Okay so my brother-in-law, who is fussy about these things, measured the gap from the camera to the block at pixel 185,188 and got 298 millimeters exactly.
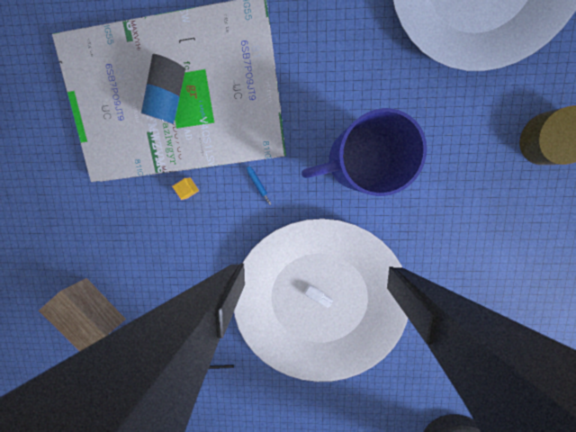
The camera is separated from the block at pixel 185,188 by 298 millimeters.
